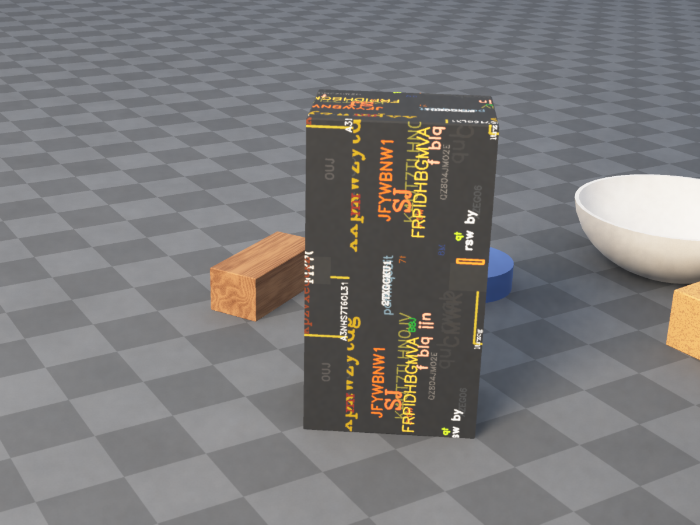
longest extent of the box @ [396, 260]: 18.1 cm
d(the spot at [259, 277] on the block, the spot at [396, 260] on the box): 17.8 cm
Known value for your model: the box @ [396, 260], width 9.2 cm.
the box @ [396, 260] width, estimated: 9.2 cm
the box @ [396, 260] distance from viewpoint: 54 cm
